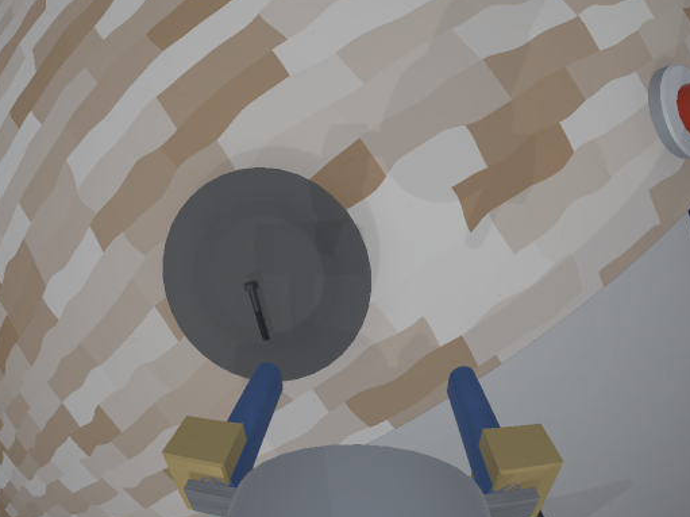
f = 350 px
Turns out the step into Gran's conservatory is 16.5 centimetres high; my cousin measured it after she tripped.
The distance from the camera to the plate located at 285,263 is 24.9 centimetres.
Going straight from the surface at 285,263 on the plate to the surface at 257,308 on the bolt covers 3.8 centimetres.
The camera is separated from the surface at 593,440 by 111.4 centimetres.
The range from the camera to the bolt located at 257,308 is 24.7 centimetres.
